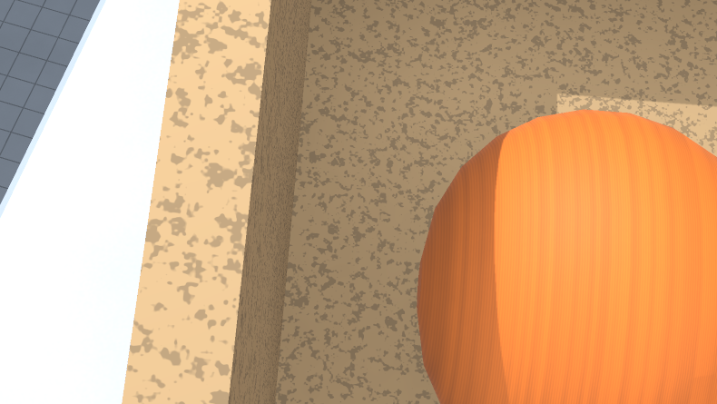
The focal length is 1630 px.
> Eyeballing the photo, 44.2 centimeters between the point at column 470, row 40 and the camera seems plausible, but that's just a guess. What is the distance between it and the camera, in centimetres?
36.9 cm
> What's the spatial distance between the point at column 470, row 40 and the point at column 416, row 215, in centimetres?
4.8 cm
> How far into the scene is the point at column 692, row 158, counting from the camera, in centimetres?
28.2 cm
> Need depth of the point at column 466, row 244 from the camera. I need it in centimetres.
27.9 cm
